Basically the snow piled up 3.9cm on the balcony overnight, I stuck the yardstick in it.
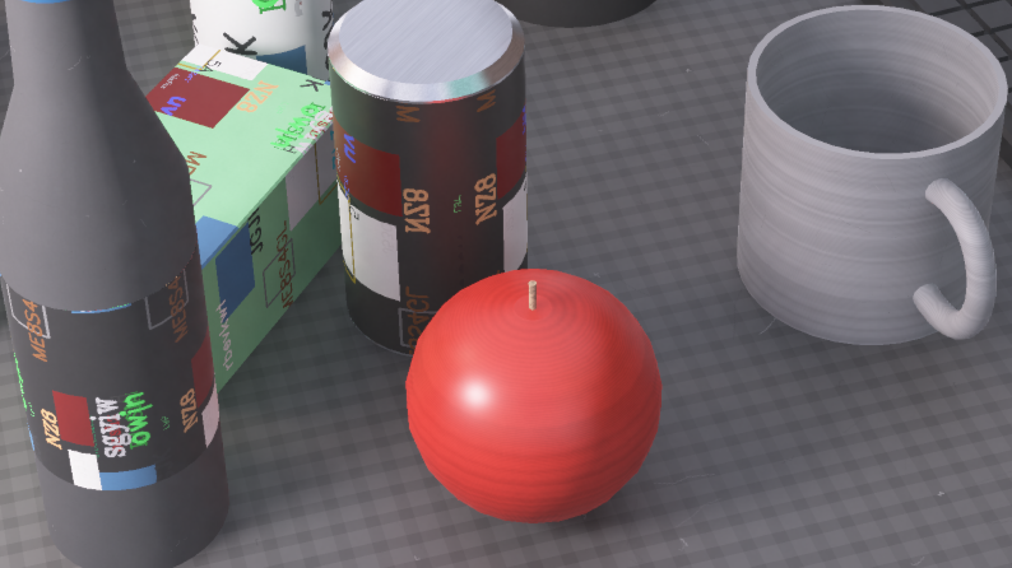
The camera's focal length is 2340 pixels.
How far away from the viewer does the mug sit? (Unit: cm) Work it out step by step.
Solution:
Physical size ≈ 8.8 cm
Opposite edges: (742, 168), (994, 182)
Apparent size = sqrt((994 - 742)^2 + (182 - 168)^2) = 252 px
Distance = focal length * physical size / apparent size = 2340 * 8.8 / 252 = 81.7 cm
